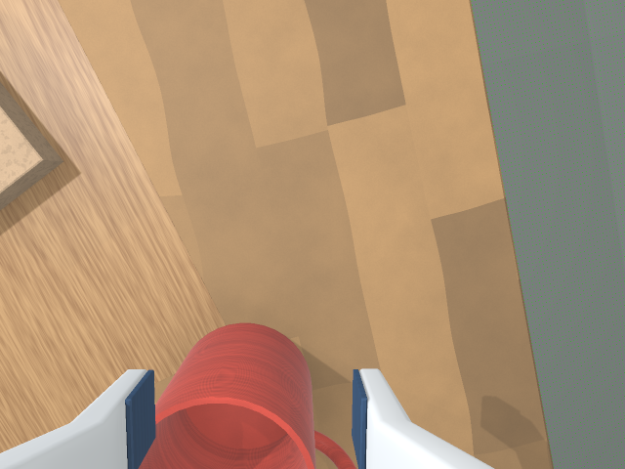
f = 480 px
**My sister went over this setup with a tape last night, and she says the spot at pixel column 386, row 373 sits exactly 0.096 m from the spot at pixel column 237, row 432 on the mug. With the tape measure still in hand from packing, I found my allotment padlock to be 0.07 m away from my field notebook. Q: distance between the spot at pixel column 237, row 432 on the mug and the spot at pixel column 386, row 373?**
0.096 m

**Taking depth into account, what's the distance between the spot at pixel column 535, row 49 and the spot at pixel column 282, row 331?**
About 0.989 m

